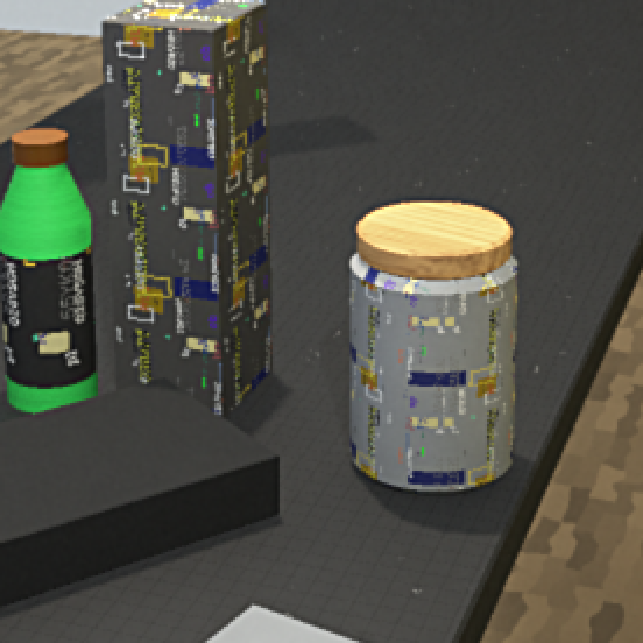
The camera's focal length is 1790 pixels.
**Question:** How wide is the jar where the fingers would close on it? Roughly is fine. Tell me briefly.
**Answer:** Measured across, the jar comes to 8 cm.

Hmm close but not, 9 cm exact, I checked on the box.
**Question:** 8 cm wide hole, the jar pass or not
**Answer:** No

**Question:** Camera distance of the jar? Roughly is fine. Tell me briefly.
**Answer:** In camera coordinates, the jar has a depth of 98 cm.

